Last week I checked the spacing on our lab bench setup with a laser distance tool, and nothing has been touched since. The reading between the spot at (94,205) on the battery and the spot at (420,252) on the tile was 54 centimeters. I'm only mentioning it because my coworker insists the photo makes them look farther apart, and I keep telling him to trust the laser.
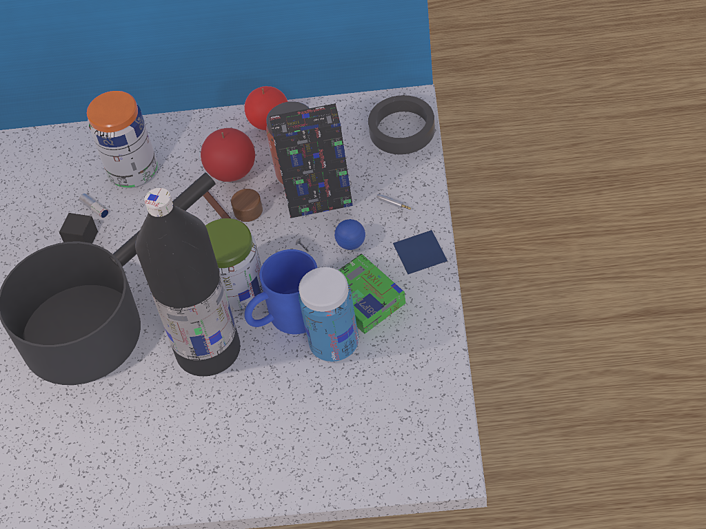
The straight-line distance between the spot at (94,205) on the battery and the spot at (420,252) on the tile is 54 centimeters.
